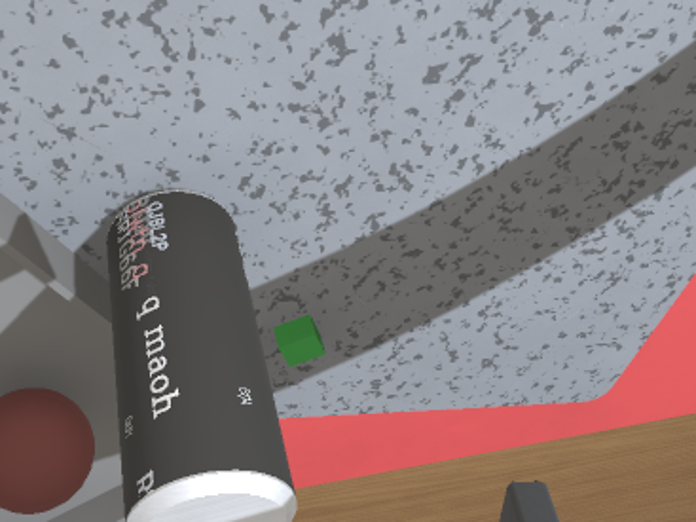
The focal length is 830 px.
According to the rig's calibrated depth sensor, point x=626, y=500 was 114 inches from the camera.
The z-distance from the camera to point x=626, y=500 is 114 inches.
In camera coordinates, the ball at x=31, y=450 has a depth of 16 inches.
